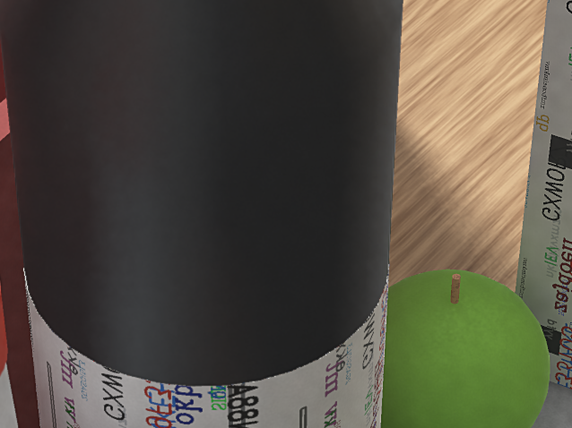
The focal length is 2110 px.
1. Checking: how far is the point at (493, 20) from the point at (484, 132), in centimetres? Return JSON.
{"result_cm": 7.2}
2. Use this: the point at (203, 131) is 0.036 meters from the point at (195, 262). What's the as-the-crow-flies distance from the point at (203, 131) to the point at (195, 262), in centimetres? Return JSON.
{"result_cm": 3.6}
